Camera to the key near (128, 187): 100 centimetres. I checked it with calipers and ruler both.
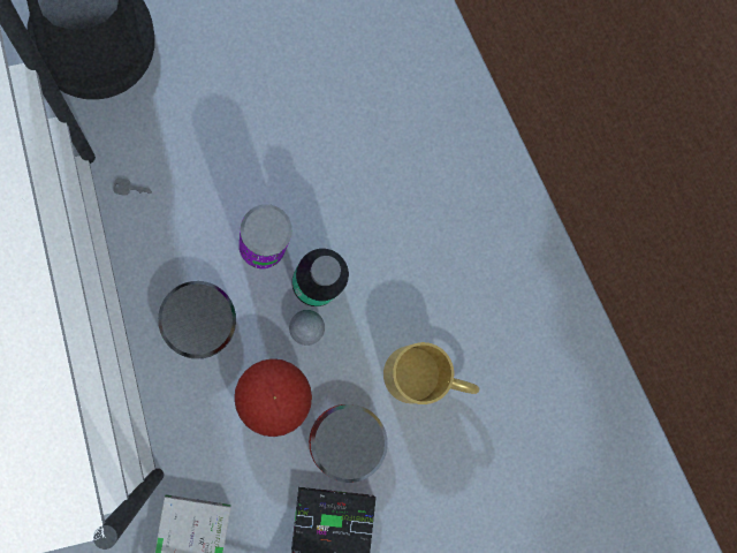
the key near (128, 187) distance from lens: 100 centimetres
